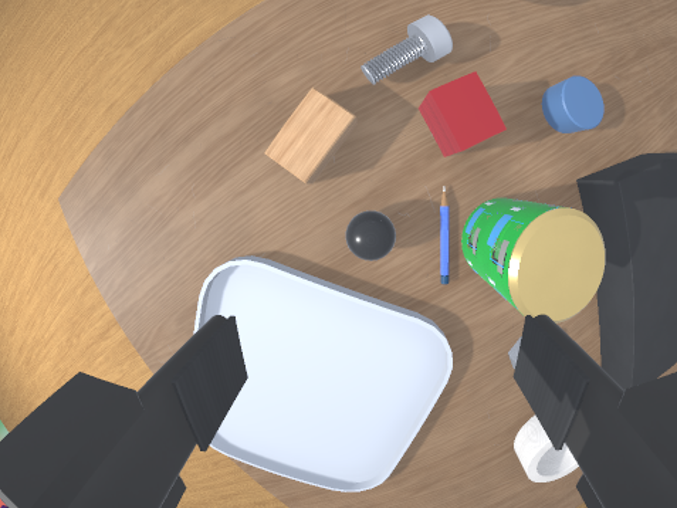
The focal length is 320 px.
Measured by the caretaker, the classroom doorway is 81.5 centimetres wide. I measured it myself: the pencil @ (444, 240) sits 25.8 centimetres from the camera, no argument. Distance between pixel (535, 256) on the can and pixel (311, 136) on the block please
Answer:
I get 17.3 centimetres.
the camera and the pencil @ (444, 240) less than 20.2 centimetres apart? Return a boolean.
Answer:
False
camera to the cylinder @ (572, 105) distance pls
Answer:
The depth is 19.1 centimetres.
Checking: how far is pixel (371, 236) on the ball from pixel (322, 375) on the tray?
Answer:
Straight line: 15.7 centimetres.
